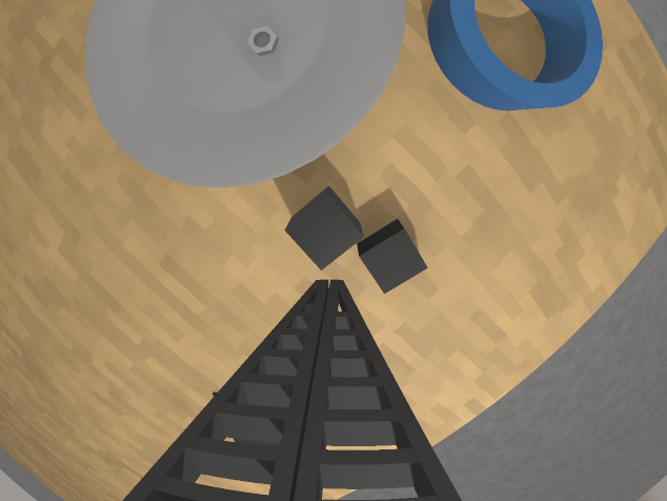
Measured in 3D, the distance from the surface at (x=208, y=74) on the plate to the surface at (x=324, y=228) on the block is 12.4 cm.
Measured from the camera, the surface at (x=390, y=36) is 16.9 cm away.
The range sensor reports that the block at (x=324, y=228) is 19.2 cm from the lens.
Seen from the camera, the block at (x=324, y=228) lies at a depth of 19.2 cm.
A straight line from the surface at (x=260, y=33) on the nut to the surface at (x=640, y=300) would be 170.7 cm long.
